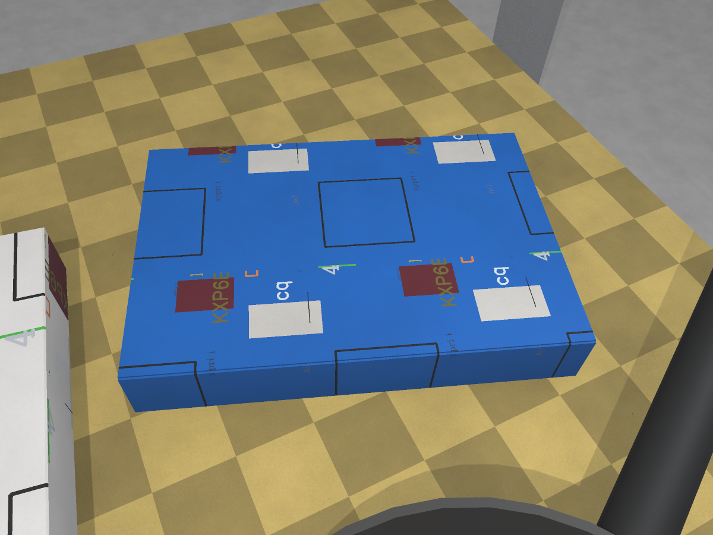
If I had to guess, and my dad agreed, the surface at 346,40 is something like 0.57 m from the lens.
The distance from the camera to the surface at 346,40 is 0.506 m.
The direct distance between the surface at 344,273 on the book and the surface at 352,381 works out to 0.054 m.
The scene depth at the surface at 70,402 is 0.303 m.
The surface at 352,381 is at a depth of 0.304 m.
